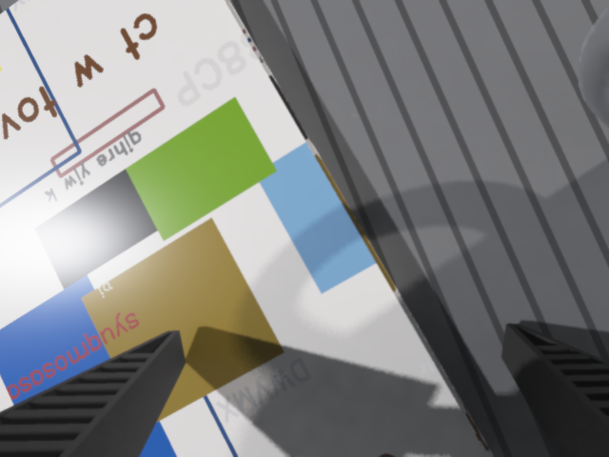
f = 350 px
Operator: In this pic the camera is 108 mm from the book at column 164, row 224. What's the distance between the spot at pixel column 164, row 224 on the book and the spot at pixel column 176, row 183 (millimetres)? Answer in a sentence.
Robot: It comes to 13 mm.
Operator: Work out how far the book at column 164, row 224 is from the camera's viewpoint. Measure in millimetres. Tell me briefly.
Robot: 108 mm.
